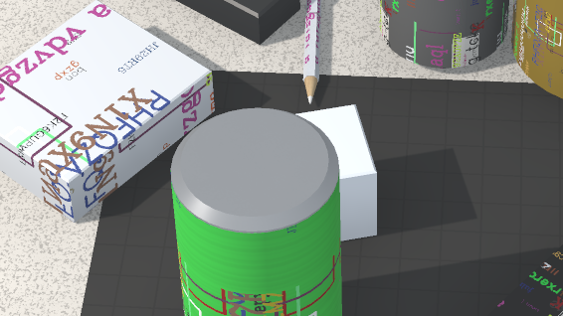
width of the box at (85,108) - 9.8 centimetres
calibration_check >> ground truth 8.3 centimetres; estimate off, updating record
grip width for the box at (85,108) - 8.3 centimetres
